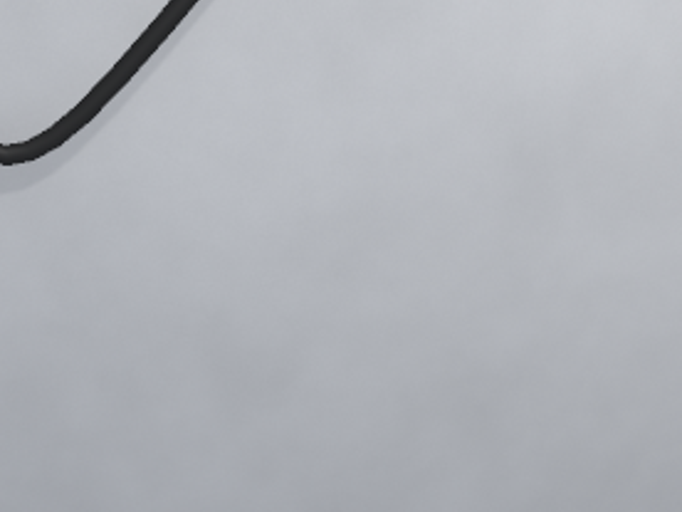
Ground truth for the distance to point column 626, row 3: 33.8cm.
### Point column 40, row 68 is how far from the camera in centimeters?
29.5cm.

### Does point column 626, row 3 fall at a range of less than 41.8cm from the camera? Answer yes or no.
Yes.

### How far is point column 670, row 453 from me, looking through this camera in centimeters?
41.9cm.

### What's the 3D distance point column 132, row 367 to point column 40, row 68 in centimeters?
10.1cm.

